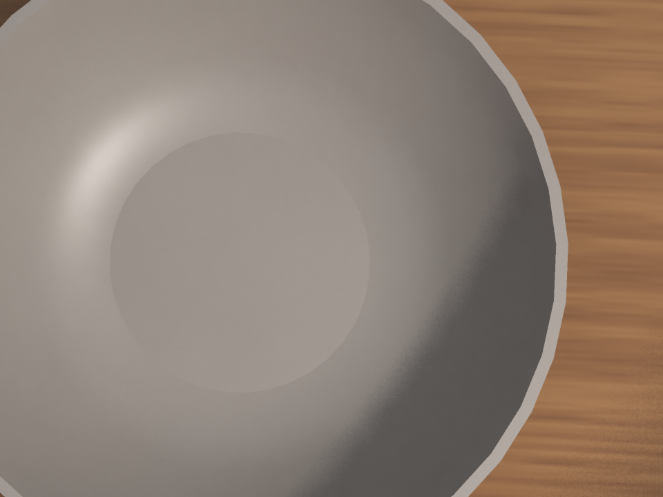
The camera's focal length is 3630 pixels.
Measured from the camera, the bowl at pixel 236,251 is 0.947 metres away.
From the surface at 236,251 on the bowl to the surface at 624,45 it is 0.115 metres.
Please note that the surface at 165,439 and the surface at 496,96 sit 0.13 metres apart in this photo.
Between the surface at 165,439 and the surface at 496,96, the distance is 0.13 metres.
